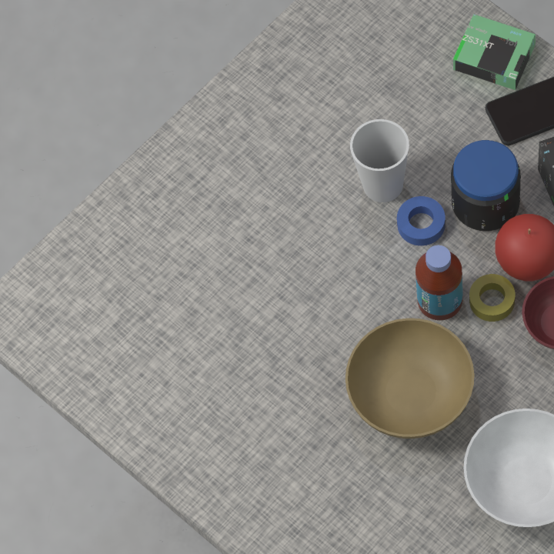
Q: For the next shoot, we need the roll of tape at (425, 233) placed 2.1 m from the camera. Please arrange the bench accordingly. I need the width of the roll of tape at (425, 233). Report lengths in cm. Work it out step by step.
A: Depth ≈ 275.1 cm
Opposite edges: (397, 221), (445, 221)
Size in pixels = 445 - 397 = 48 px
Focal length ≈ 2180 px
Physical size = depth * size in pixels / focal length = 275.1 * 48 / 2180 = 6.1 cm
